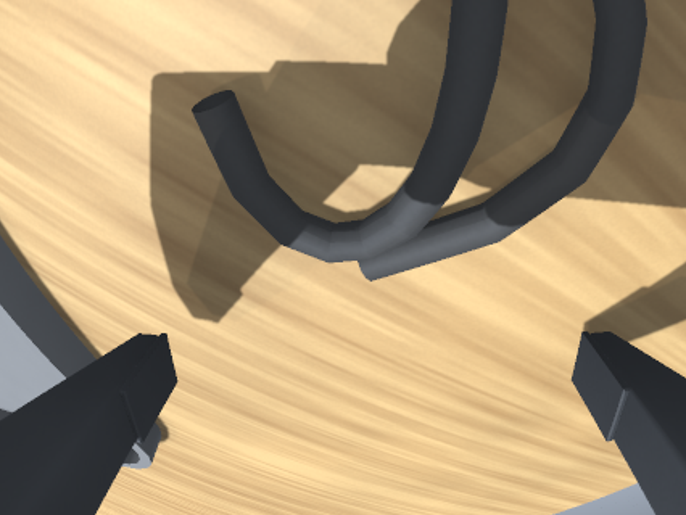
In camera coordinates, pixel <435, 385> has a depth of 11.1 cm.
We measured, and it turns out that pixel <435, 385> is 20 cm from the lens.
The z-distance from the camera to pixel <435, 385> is 20 cm.
